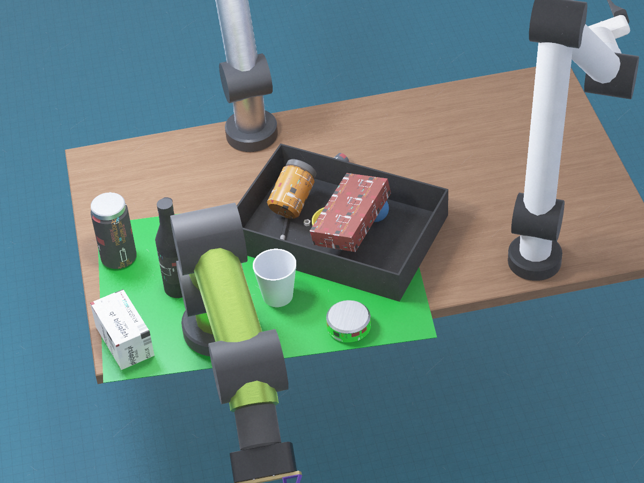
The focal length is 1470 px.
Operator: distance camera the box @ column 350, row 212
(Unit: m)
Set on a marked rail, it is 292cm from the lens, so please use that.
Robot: 2.92 meters.
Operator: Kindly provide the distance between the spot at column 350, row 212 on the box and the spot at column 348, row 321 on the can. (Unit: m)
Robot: ~0.24 meters.
